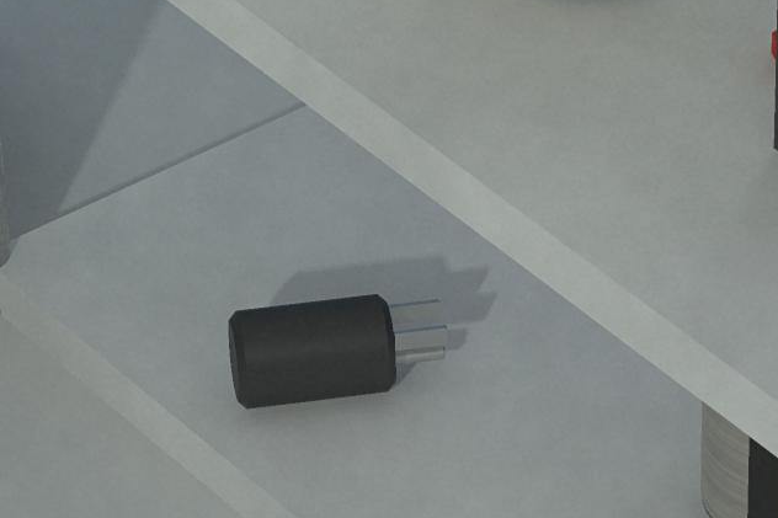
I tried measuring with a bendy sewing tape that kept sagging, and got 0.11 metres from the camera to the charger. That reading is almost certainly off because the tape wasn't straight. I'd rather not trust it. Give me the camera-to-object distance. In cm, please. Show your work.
Real size ≈ 2.9 cm
Edges: (333, 300), (345, 396)
Size in the image = √((345 - 333)² + (396 - 300)²) = 97 px
Focal length ≈ 5310 px
Distance from the camera = focal length × real size / size in the image = 5310 × 2.9 / 97 = 158.8 cm
